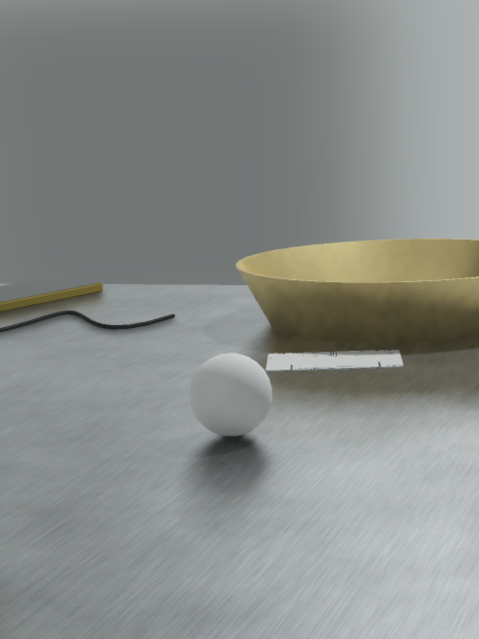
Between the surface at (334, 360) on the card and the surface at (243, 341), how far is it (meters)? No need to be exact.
0.1 metres
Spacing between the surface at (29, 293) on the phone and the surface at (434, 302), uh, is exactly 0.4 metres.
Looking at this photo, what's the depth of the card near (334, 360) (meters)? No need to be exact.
0.93 metres
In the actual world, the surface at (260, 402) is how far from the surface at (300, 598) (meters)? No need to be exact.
0.23 metres
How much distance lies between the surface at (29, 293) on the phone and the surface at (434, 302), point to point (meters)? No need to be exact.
0.4 metres
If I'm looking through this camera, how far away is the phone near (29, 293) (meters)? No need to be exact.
1.23 metres
